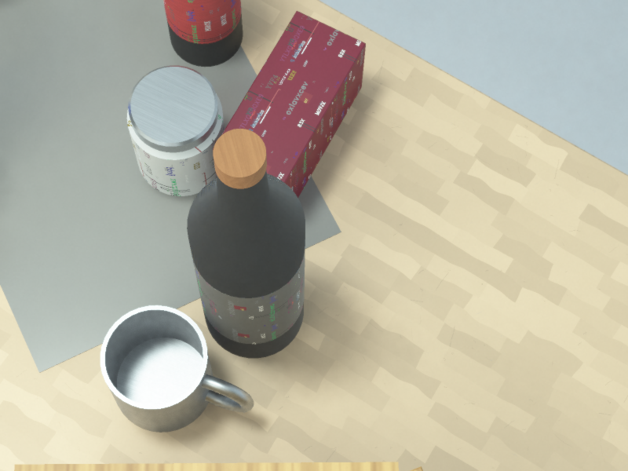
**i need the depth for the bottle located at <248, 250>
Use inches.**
34.2

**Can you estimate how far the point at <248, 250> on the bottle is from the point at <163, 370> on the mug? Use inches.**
8.7

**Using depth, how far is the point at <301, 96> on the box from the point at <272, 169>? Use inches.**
2.5

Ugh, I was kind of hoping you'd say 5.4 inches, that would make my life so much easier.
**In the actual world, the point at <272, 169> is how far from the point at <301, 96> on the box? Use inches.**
2.5

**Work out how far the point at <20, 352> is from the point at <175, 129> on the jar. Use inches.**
8.2

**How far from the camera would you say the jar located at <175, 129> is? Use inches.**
40.2

